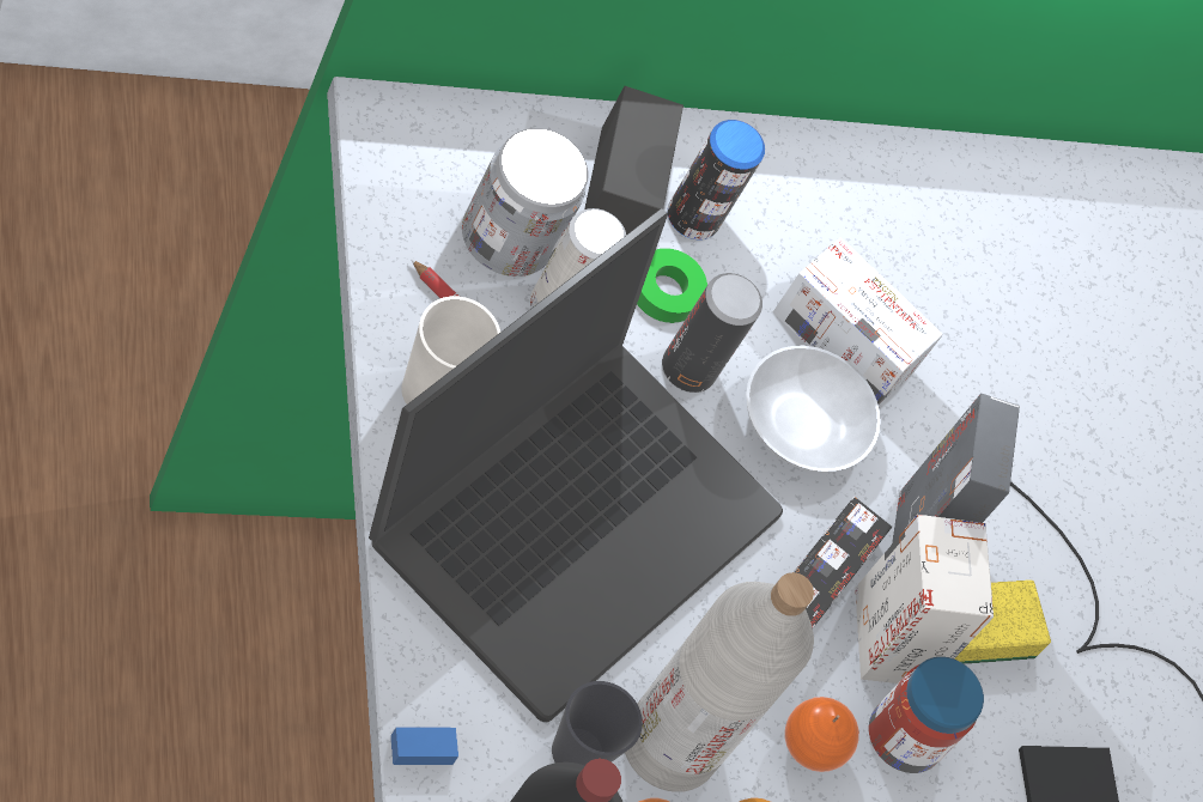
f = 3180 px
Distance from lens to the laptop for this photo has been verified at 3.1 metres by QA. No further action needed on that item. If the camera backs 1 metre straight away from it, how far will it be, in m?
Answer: 4.1 metres
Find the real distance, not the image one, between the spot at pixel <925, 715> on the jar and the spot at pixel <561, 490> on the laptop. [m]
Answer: 0.4 metres
